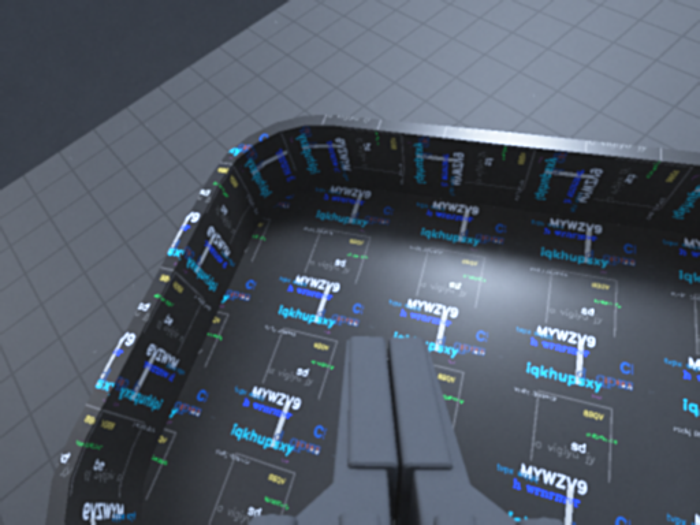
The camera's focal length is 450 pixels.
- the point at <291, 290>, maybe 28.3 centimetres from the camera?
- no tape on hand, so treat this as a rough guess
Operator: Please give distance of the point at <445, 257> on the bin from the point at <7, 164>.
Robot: That's roughly 182.4 centimetres.
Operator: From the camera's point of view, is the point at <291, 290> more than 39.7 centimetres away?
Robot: No.
